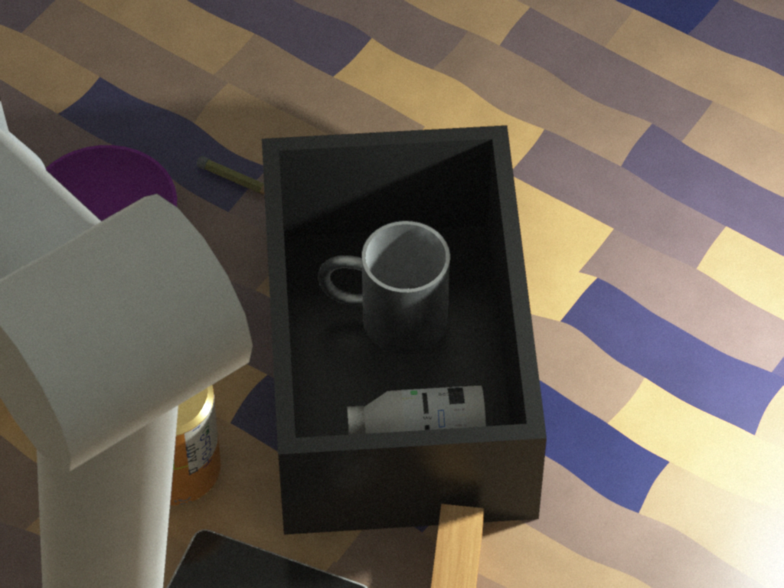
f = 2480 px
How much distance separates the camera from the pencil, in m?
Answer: 2.12 metres
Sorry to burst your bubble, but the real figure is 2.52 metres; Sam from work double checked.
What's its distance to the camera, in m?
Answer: 2.52 metres
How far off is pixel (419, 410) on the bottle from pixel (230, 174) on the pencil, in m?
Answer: 0.37 metres
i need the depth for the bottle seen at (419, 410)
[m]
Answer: 2.29 metres
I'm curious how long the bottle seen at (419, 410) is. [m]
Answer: 0.13 metres
